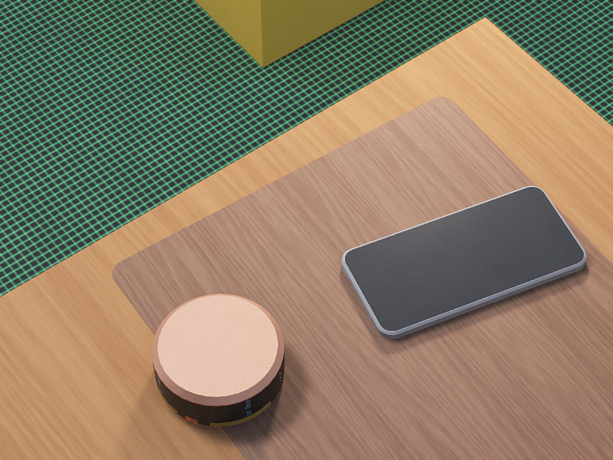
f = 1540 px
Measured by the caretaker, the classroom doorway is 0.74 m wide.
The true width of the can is 0.084 m.
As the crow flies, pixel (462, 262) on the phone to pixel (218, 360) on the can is 0.191 m.
